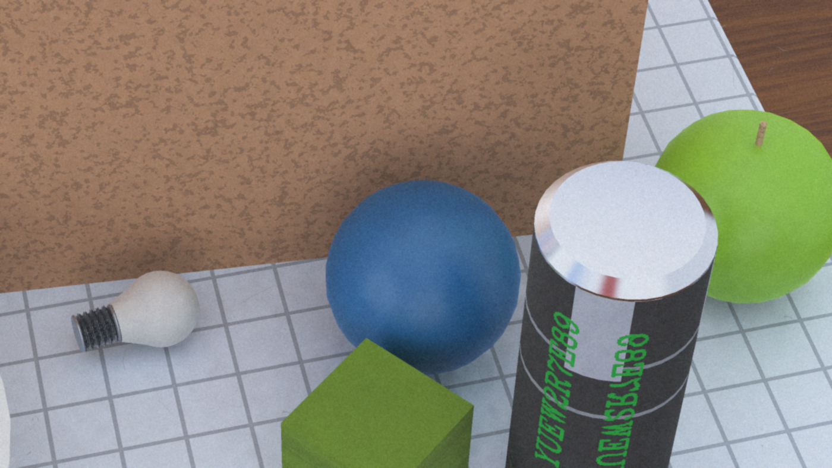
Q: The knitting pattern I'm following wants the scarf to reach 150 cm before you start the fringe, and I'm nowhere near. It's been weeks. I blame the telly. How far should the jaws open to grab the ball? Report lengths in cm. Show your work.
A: Distance: about 69.5 cm
Opposite edges: (333, 238), (515, 309)
Span in pixels = sqrt((515 - 333)^2 + (309 - 238)^2) = 195 px
Focal length: about 2070 px
Real span = distance * span in pixels / focal length = 69.5 * 195 / 2070 = 6.5 cm
